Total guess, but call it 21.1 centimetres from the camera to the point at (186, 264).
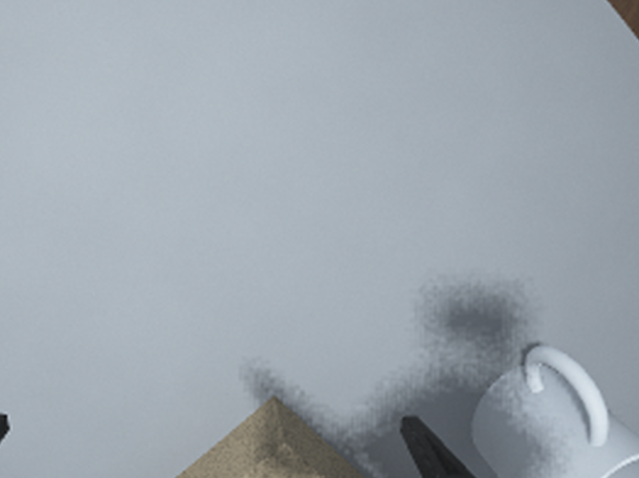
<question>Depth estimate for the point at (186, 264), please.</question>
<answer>approx. 26.7 centimetres</answer>
